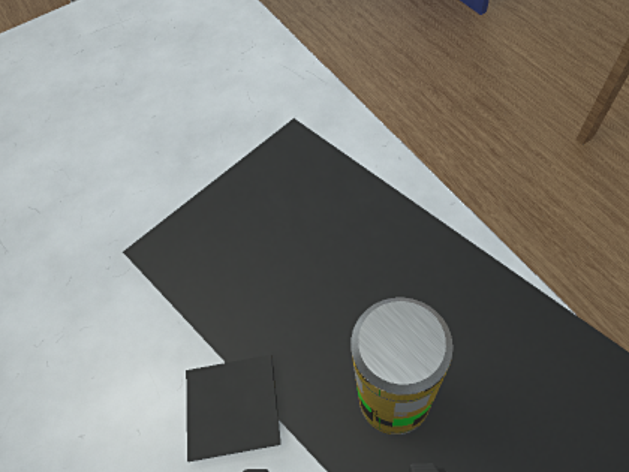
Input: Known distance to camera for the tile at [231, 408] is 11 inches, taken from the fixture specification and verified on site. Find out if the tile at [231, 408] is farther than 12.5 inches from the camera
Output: No.
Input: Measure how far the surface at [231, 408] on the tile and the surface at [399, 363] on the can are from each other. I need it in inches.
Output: 5.4
